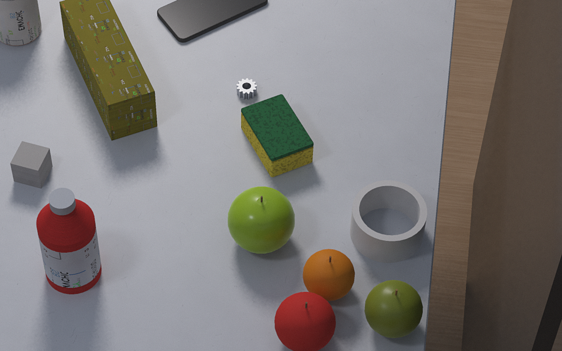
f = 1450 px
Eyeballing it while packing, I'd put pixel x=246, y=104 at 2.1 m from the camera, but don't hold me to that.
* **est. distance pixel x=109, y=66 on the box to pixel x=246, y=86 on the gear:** 0.19 m
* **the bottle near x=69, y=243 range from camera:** 1.69 m
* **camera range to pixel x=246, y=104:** 1.96 m
